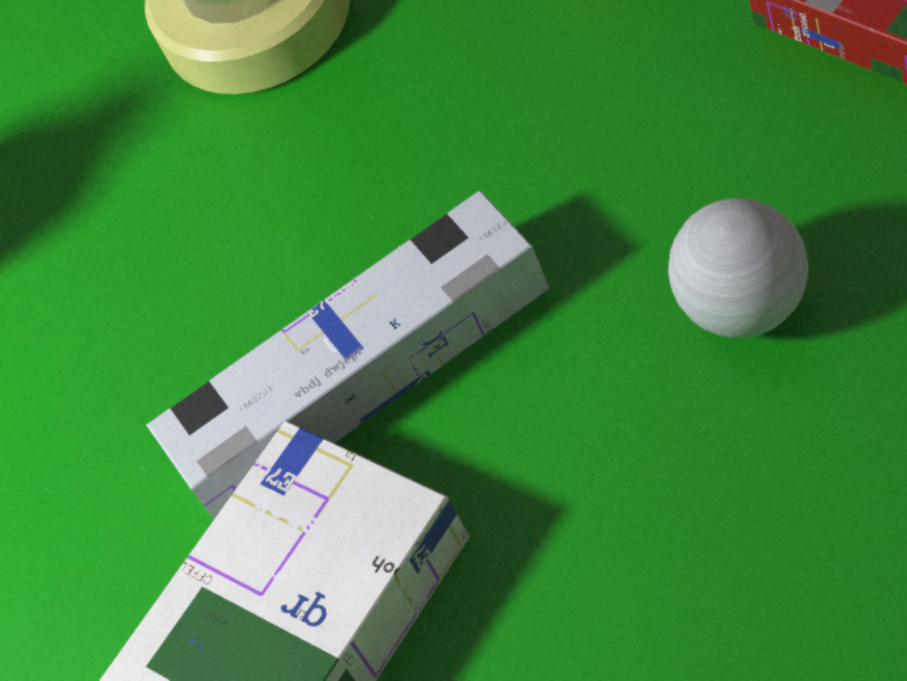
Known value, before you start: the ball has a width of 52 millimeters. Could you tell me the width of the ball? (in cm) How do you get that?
Physical span = 5.2 cm (as stated)
So the width is 5.2 cm.
